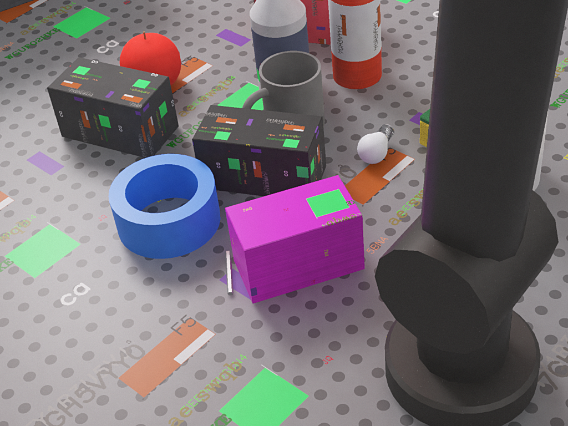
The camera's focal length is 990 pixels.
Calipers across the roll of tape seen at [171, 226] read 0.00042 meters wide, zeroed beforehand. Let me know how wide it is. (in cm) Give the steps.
0.00042 meters can't be right, so I'll go by the picture.
Distance ≈ 100.1 cm
Edges: (113, 217), (216, 195)
Size in the image = √((216 - 113)² + (217 - 195)²) = 105 px
Physical size = distance · size in the image / focal length = 100.1 · 105 / 990 = 10.6 cm
